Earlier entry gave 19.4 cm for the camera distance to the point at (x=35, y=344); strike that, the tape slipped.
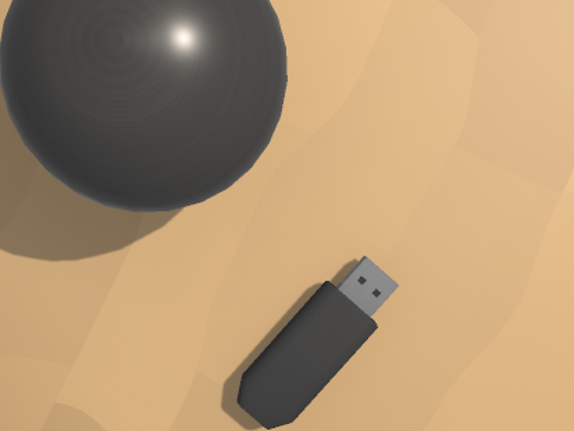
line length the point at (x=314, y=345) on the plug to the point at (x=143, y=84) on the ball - 8.8 cm
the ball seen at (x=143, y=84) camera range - 11.4 cm
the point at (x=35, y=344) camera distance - 17.9 cm
